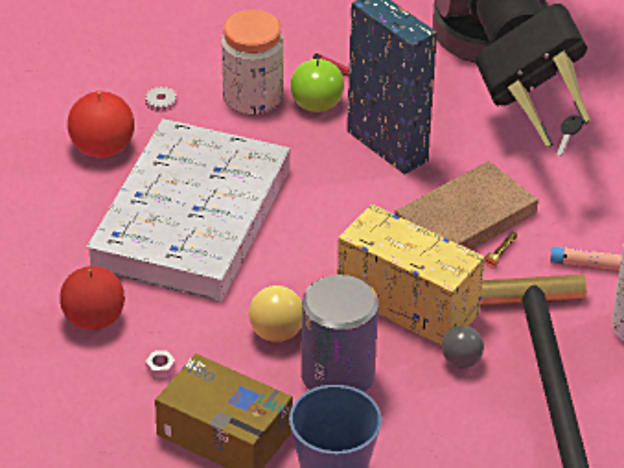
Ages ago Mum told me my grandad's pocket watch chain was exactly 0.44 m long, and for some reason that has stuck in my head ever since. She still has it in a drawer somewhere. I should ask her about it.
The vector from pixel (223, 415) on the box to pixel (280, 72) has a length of 0.52 m.
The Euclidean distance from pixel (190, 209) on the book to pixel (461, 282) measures 0.32 m.
